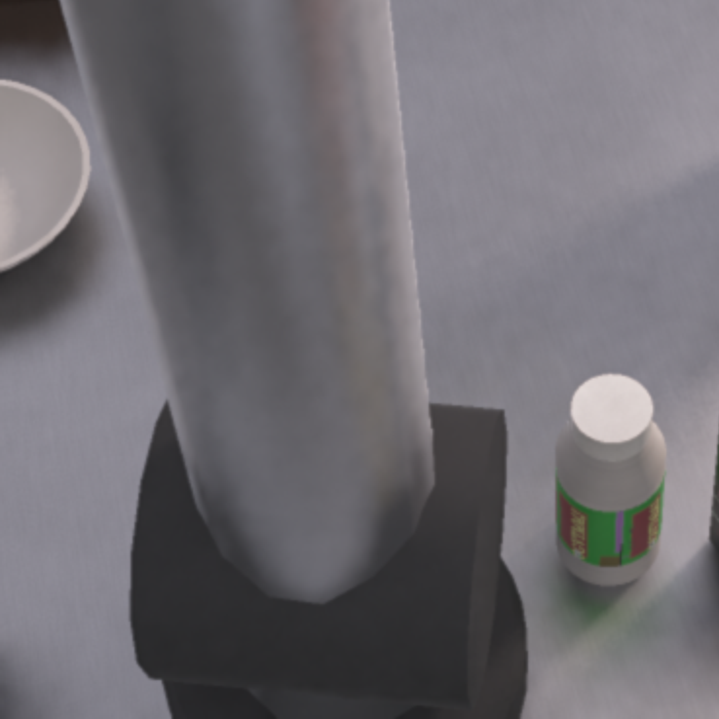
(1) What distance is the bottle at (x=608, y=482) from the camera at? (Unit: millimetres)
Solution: 864
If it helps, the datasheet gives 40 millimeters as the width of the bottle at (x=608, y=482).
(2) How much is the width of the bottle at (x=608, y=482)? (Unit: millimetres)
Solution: 40
